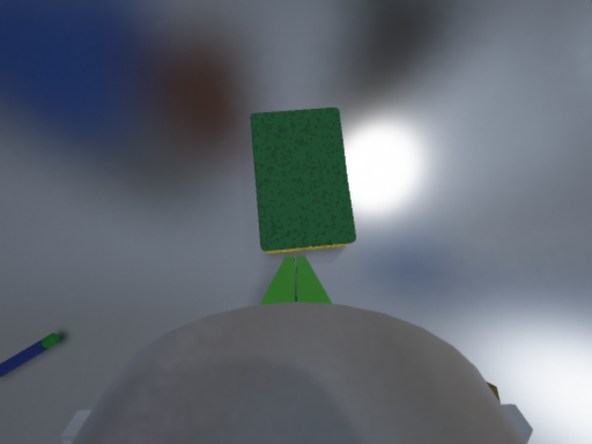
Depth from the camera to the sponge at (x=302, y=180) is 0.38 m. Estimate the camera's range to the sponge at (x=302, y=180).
0.38 m
